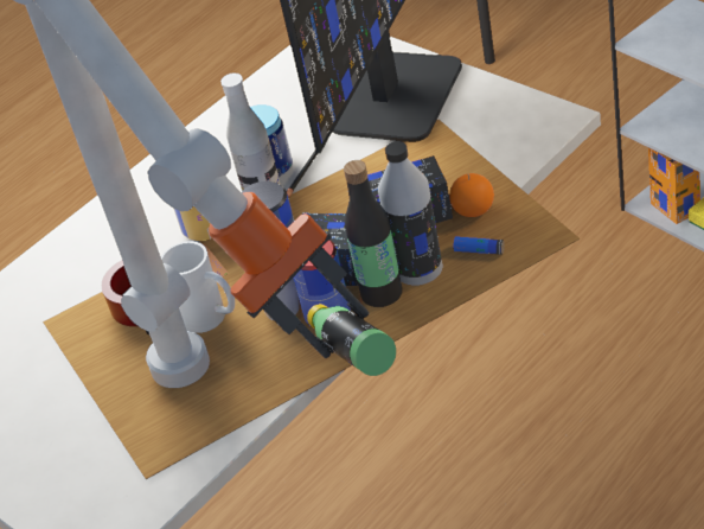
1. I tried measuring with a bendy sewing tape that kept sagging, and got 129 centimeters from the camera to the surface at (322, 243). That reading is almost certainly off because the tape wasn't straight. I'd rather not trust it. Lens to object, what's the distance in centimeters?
Estimated at 171 centimeters.
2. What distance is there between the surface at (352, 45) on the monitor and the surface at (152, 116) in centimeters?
Around 68 centimeters.
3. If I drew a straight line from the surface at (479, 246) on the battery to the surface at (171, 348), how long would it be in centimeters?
46 centimeters or so.
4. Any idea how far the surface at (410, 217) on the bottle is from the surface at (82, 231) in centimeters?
About 58 centimeters apart.
